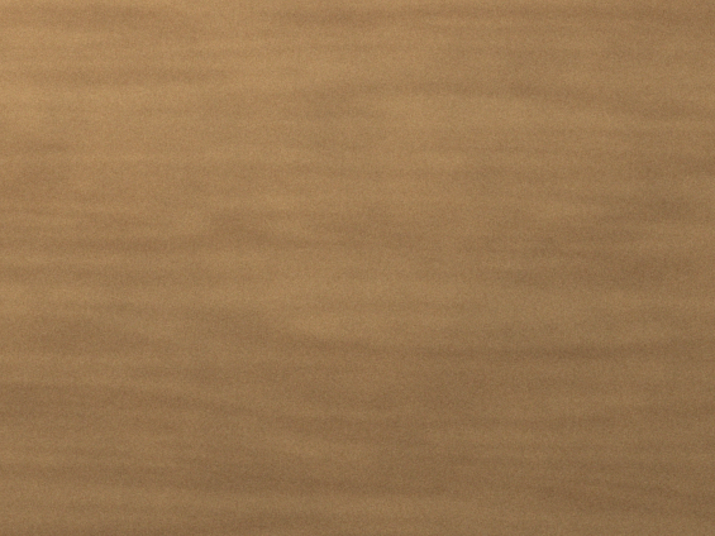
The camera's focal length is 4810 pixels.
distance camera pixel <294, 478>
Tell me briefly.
Pixel <294, 478> has a depth from the camera of 9 feet.
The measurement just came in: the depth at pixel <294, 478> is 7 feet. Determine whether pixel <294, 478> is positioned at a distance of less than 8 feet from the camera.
Yes
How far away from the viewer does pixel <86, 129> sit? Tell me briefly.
Along the camera's viewing axis, pixel <86, 129> is 7 feet out.
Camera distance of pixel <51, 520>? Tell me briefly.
The depth of pixel <51, 520> is 7 feet.
